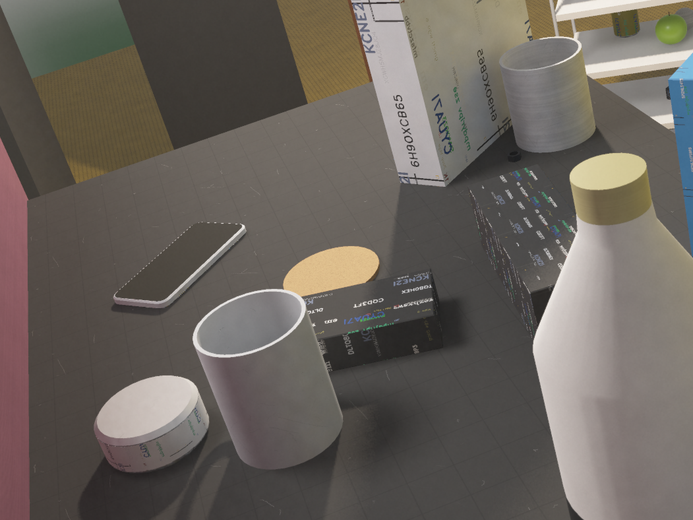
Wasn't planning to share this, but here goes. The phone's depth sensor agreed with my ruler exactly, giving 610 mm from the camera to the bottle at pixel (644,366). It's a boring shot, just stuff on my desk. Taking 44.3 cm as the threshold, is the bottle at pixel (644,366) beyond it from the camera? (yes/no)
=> Yes.
